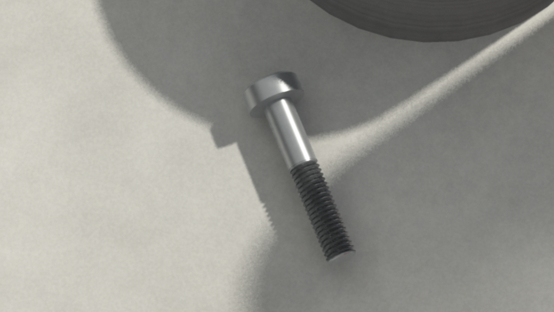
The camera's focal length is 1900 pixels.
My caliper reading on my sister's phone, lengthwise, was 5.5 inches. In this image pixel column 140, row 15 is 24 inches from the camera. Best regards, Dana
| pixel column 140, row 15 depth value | 24 inches |
